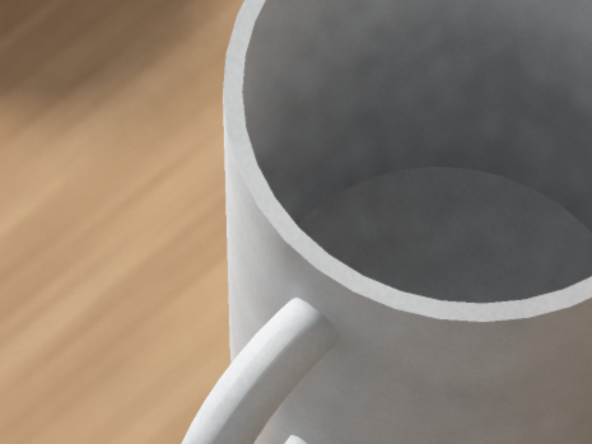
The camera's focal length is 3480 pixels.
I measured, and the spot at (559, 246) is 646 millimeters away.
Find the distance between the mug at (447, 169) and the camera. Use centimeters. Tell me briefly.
The range from the camera to the mug at (447, 169) is 65.2 cm.
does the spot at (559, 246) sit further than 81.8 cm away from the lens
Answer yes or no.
No
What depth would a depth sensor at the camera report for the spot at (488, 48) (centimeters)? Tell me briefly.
The depth of the spot at (488, 48) is 60.6 cm.
